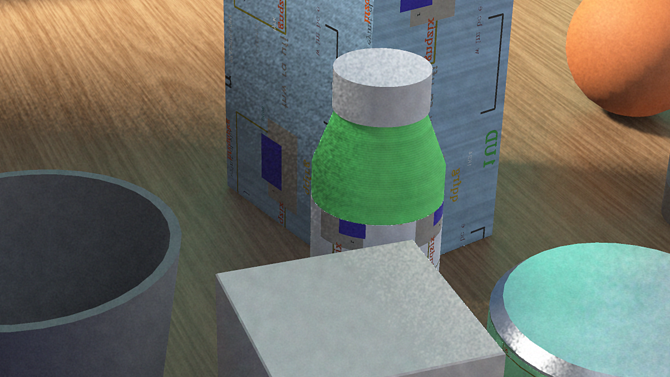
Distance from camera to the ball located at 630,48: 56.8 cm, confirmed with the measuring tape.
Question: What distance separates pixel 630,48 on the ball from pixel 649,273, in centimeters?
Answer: Approx. 17.7 cm

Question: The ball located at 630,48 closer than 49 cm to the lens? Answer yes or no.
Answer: No

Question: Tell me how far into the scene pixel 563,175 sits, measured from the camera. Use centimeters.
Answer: Approx. 55.4 cm

